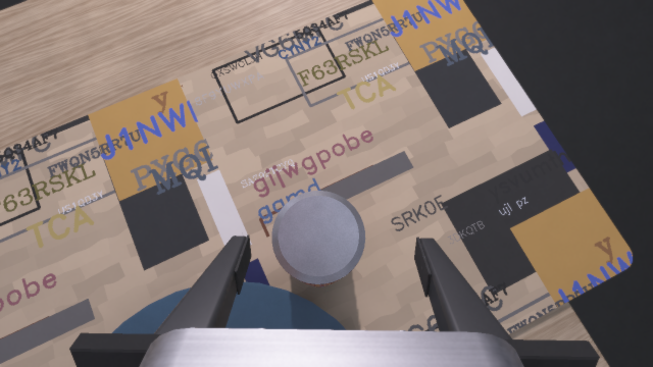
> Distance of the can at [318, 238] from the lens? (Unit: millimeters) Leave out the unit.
222
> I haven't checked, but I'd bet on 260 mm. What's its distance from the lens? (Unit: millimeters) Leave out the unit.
222
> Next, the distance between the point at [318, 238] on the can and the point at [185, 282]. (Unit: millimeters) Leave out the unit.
178
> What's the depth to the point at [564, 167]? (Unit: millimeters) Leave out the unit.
377
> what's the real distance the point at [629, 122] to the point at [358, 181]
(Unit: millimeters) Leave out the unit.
1030
